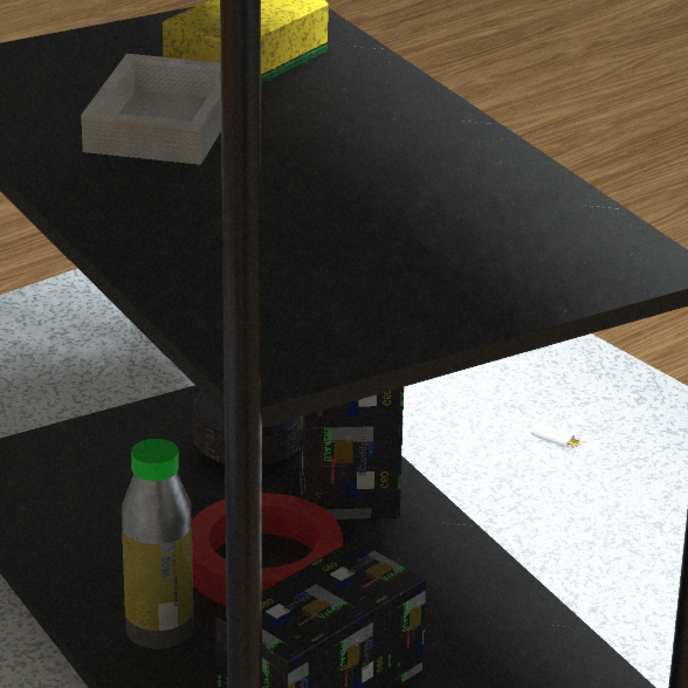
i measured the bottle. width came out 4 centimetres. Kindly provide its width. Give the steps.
Physical span = 4.0 cm, as given
There's nothing to calculate: the width is 4.0 cm.
